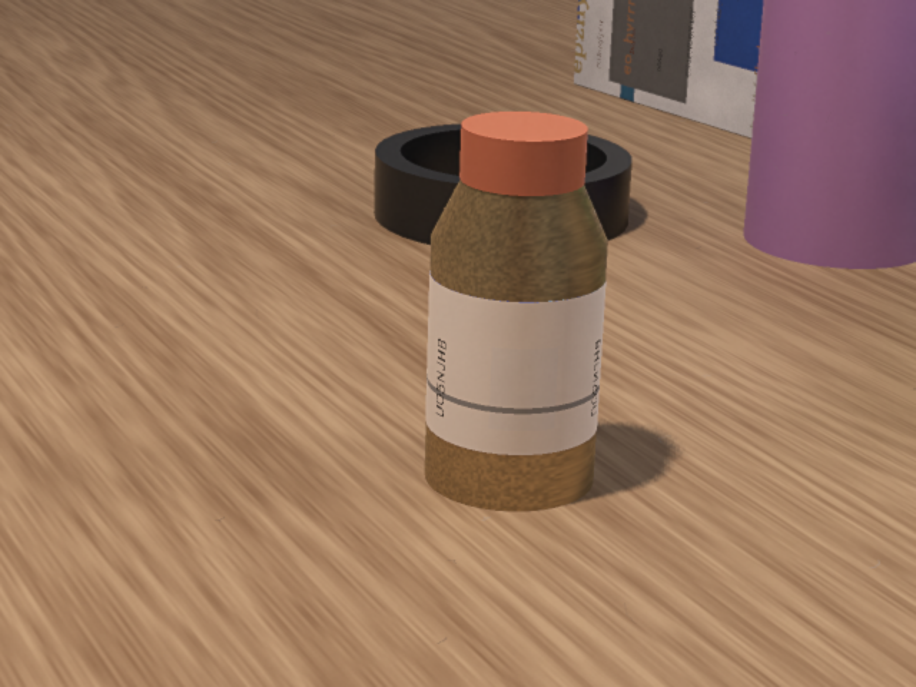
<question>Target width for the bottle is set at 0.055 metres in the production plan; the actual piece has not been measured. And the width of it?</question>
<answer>0.042 metres.</answer>
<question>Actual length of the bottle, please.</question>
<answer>0.097 metres.</answer>
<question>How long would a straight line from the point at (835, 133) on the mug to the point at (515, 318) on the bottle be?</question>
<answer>0.236 metres.</answer>
